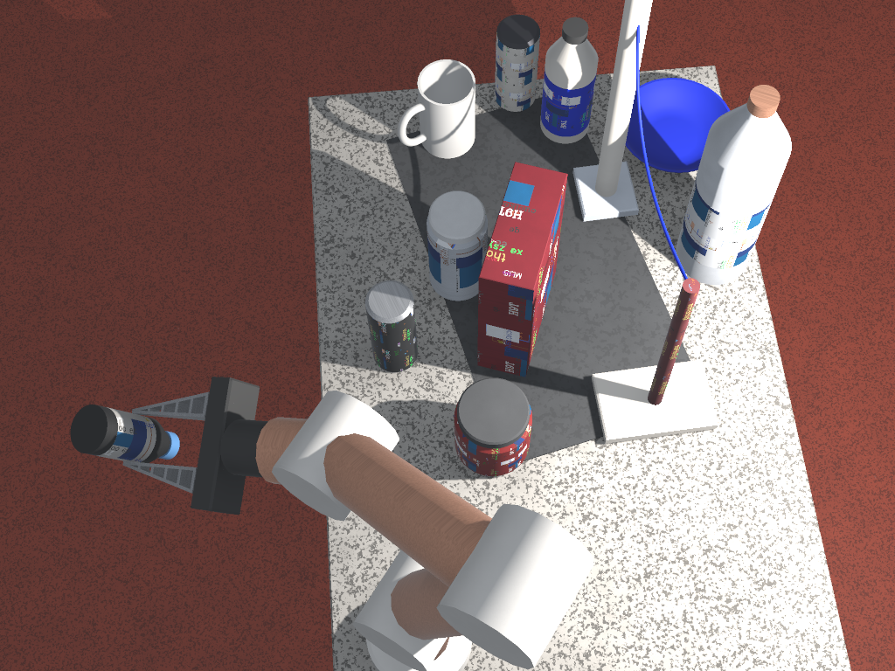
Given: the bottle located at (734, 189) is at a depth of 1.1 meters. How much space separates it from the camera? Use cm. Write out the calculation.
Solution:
Distance ≈ 110.0 cm (from the question)
So the depth is 110.0 cm.
